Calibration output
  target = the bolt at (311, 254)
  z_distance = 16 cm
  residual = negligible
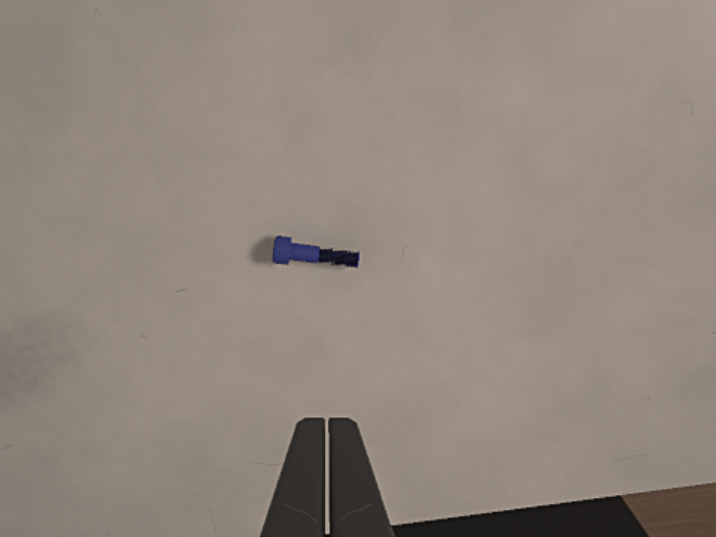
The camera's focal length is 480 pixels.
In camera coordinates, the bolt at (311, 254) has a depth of 16 cm.
